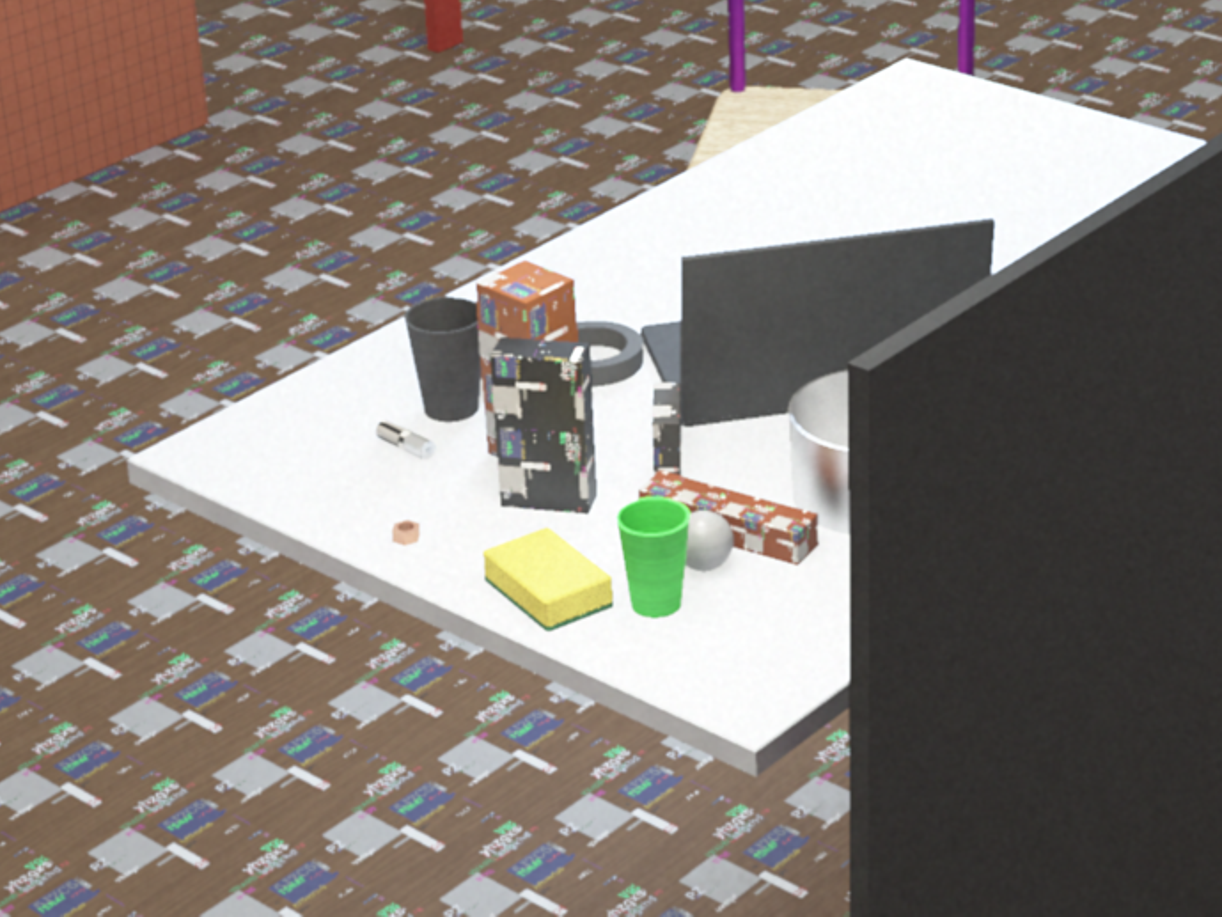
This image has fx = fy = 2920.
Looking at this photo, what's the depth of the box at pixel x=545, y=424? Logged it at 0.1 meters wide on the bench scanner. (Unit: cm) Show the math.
True size ≈ 10.0 cm, as given
Edges: (495, 428), (593, 423)
Apparent size = √((593 - 495)² + (428 - 423)²) = 98 px
Distance = focal length × true size / apparent size = 2920 × 10.0 / 98 = 298.0 cm
